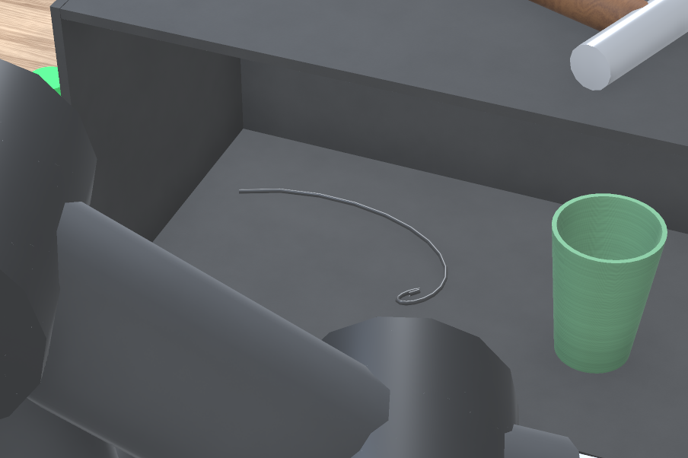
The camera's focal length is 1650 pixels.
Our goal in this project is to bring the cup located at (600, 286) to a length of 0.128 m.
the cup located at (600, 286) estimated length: 0.115 m
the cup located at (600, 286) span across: 0.061 m
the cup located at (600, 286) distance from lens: 1.019 m
